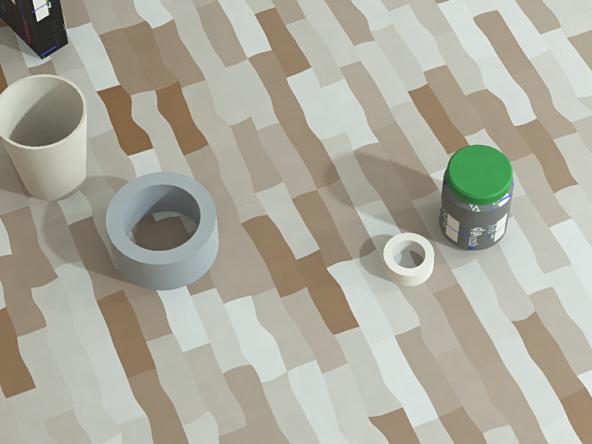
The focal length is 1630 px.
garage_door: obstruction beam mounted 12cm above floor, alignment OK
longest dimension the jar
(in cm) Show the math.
Distance ≈ 156.5 cm
Edge pixels: (471, 249), (482, 145)
Size in pixels = √((482 − 471)² + (249 − 145)²) = 105 px
Actual size = distance × size in pixels / focal length = 156.5 × 105 / 1630 = 10.1 cm
